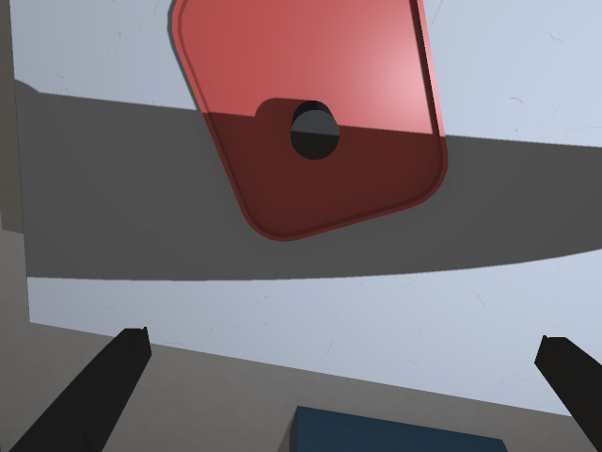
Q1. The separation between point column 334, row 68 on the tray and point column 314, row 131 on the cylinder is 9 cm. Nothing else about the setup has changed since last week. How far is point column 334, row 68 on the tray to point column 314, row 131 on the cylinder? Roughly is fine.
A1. 9 cm

